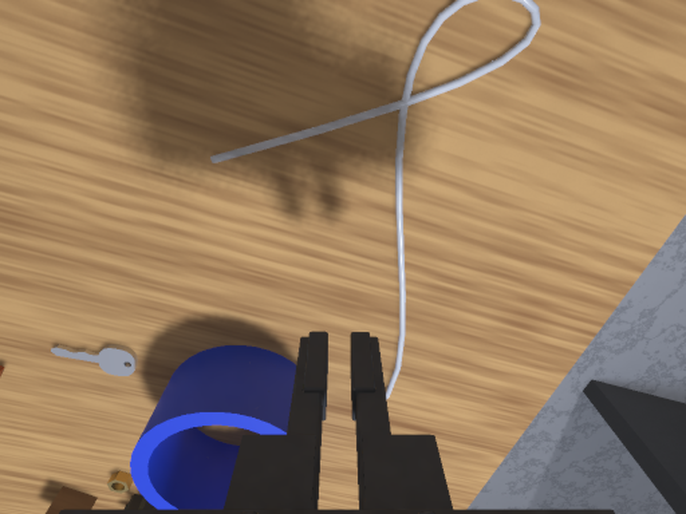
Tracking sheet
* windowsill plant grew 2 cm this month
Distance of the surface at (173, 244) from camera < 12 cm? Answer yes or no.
no

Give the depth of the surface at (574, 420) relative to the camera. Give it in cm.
roughly 126 cm

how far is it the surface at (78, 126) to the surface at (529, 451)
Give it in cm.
roughly 154 cm

